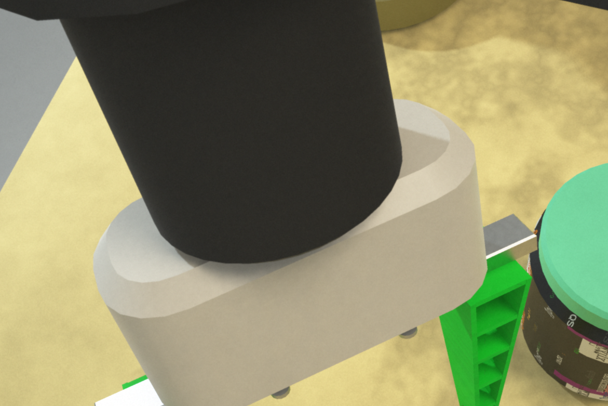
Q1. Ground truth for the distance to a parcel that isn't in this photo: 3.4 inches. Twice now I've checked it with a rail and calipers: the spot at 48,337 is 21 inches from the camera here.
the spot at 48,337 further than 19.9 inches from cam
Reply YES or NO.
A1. YES

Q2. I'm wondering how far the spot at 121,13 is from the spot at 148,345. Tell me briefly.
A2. 3.7 inches

